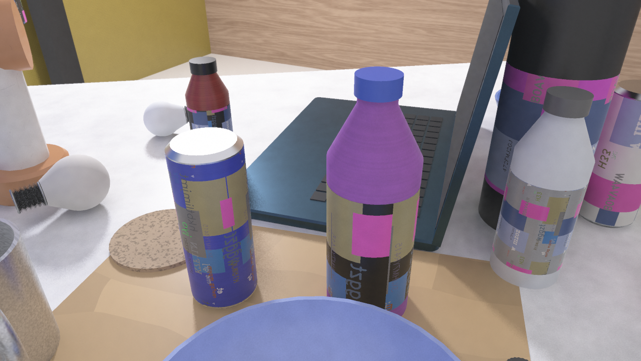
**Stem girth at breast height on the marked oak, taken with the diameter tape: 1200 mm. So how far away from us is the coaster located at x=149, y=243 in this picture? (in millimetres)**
431 mm

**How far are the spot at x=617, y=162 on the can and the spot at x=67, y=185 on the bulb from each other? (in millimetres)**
516 mm

